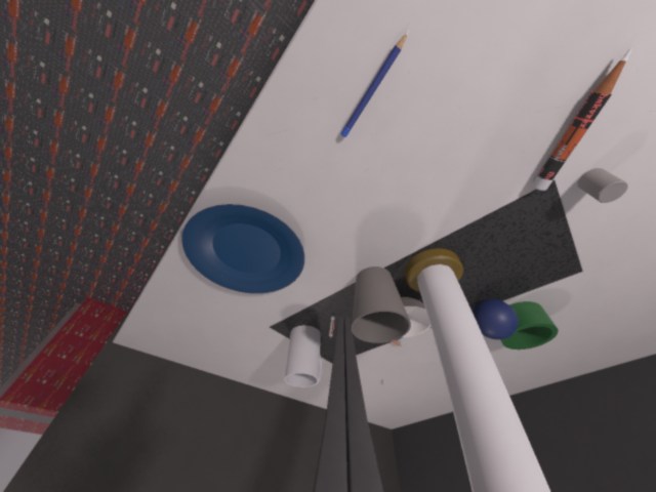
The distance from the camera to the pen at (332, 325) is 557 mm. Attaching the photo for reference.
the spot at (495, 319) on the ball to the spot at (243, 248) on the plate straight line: 439 mm
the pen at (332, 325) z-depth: 557 mm
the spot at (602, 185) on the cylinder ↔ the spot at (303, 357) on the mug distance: 515 mm
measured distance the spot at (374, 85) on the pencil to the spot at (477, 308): 416 mm
